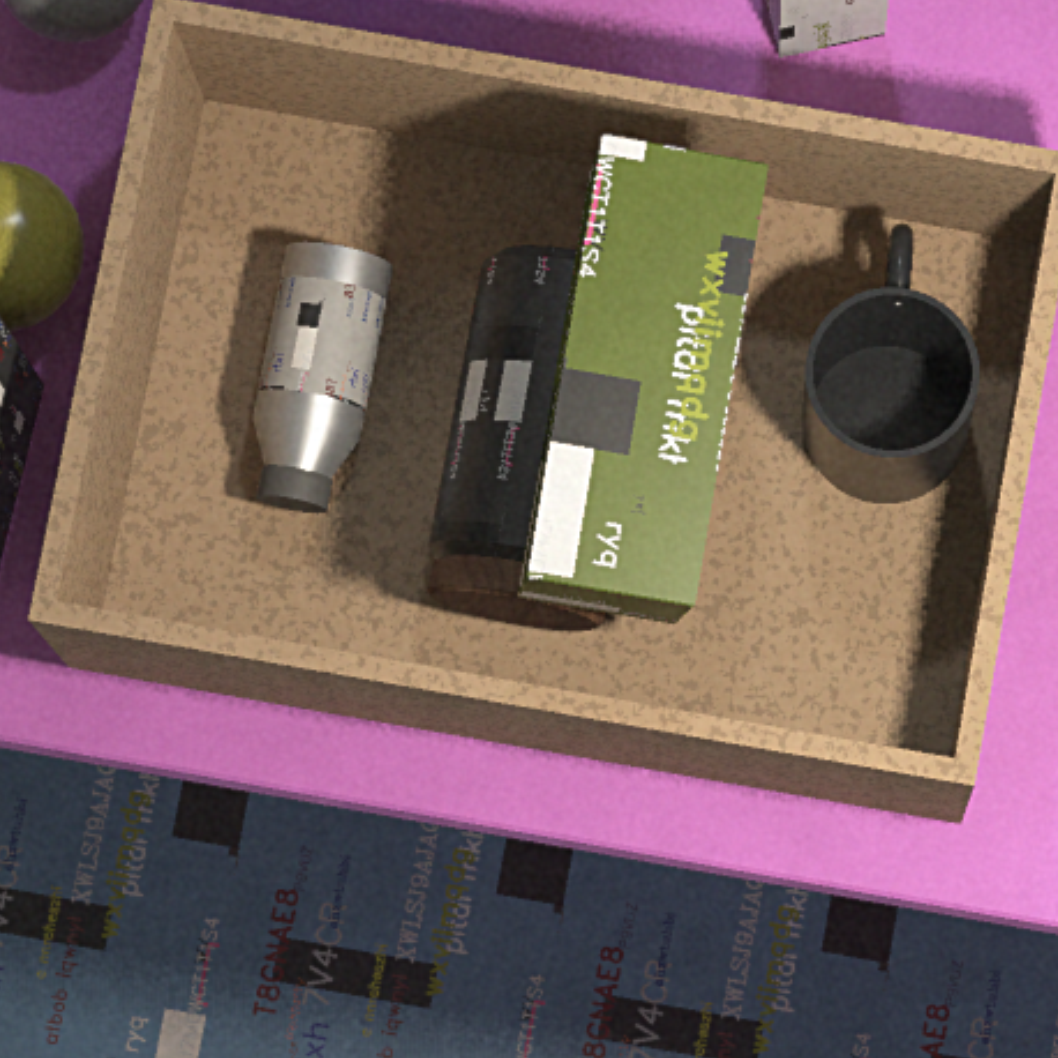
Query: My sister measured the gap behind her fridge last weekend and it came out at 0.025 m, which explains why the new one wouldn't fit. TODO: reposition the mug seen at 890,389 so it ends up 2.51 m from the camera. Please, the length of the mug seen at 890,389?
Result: 0.12 m.
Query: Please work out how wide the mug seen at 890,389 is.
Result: 0.07 m.
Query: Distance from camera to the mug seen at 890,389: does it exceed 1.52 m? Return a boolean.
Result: True
